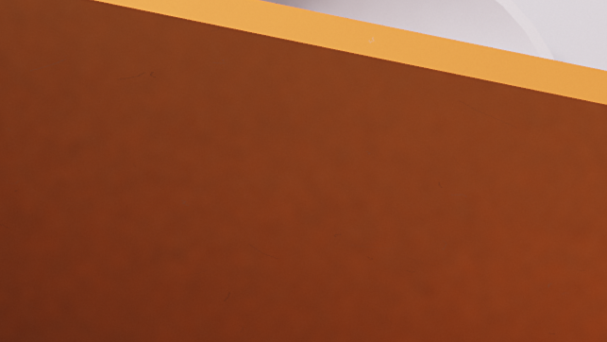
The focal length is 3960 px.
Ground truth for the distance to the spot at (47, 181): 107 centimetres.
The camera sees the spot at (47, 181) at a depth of 107 centimetres.
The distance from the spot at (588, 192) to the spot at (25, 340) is 23 centimetres.
